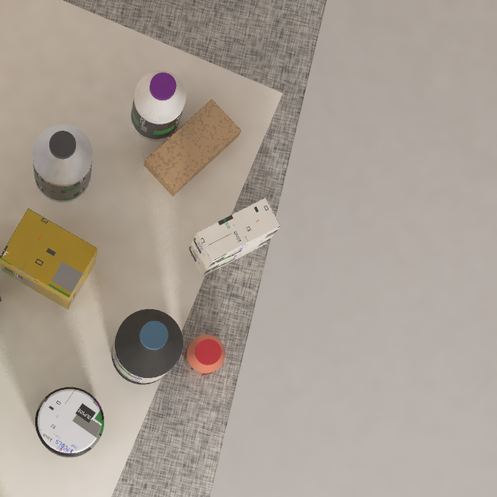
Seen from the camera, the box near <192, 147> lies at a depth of 2.32 m.
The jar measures 0.08 m across.
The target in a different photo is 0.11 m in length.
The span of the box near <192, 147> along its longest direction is 0.12 m.
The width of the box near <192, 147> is 0.05 m.
